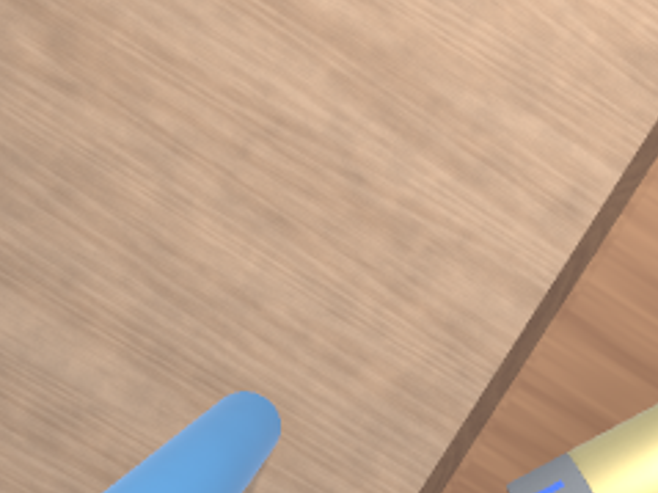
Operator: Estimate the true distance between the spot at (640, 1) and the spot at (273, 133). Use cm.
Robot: 47 cm
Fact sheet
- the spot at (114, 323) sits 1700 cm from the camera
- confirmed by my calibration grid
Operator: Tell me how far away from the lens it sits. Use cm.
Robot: That 1700 cm doesn't fit this picture. I'd estimate 93.1 cm.
